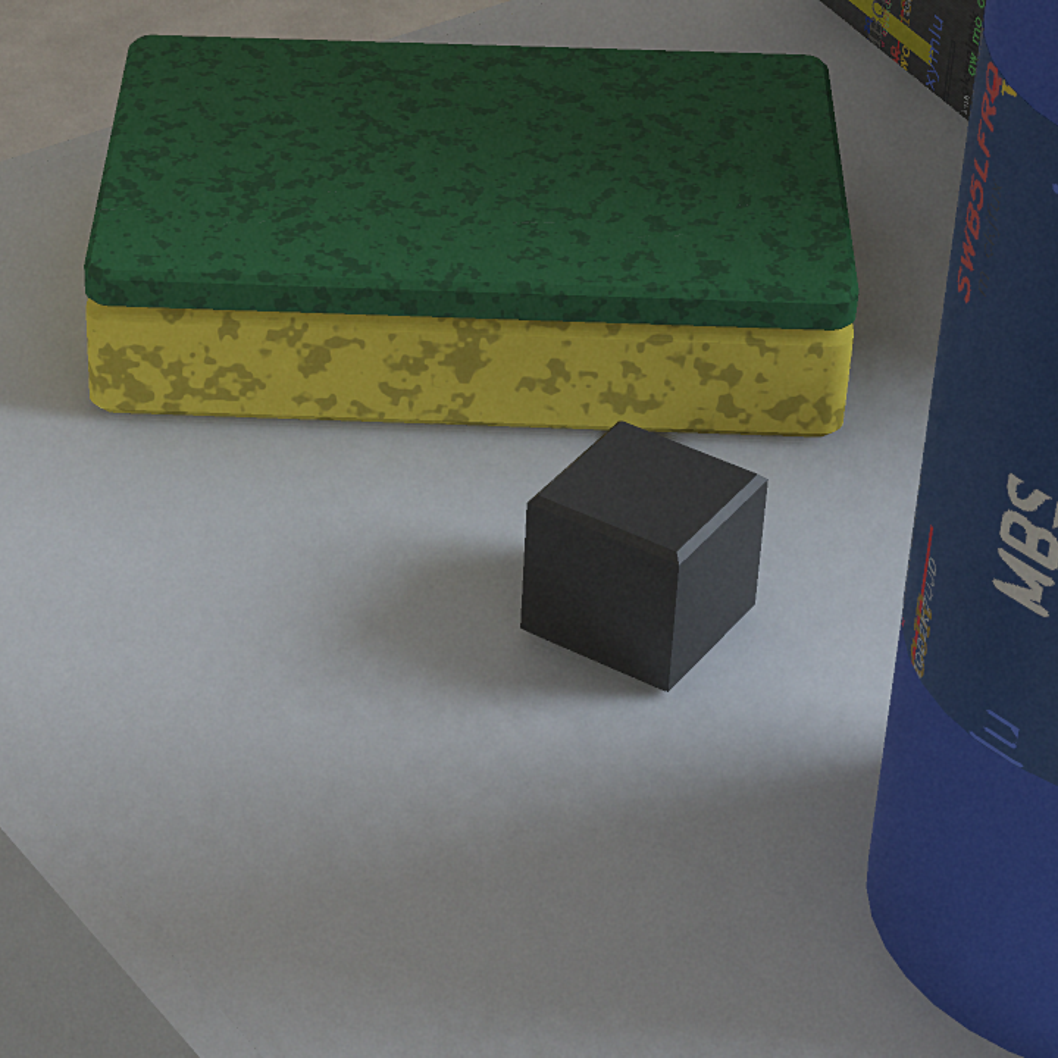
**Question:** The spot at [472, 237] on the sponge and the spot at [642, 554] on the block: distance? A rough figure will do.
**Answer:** 7 cm

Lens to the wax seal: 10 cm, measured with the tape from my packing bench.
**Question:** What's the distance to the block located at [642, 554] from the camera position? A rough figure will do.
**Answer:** 42 cm

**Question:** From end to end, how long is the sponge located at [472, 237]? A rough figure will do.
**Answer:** 11 cm

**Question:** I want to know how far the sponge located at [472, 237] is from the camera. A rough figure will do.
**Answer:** 48 cm

